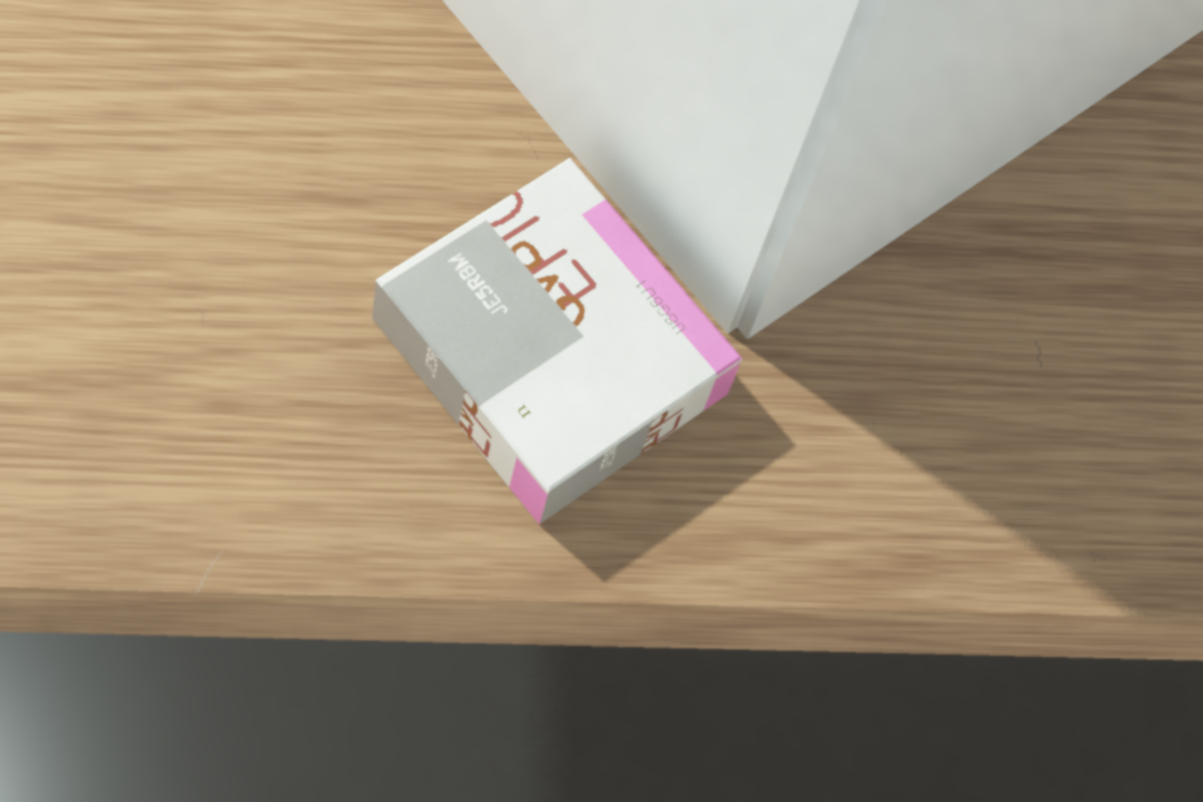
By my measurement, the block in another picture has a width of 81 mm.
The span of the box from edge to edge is 68 mm.
